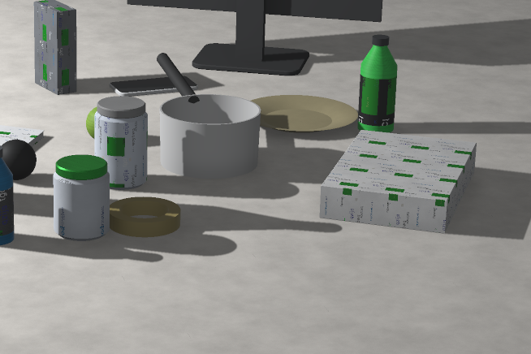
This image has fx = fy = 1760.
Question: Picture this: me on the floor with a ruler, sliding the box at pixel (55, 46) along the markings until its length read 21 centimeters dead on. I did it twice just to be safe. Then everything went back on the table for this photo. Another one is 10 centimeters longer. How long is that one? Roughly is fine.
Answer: 31 centimeters.

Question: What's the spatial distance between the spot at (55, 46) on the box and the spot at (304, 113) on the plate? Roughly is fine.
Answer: 58 centimeters.

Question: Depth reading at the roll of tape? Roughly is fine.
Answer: 315 centimeters.

